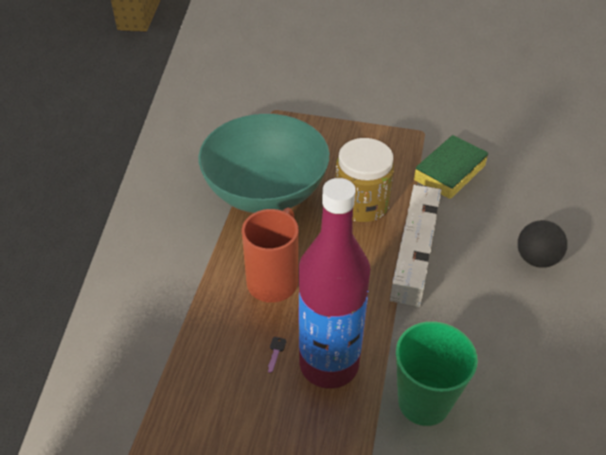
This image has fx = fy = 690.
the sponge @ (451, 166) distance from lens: 108 centimeters.
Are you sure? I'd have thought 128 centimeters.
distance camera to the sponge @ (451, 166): 108 centimeters.
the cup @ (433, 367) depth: 83 centimeters.
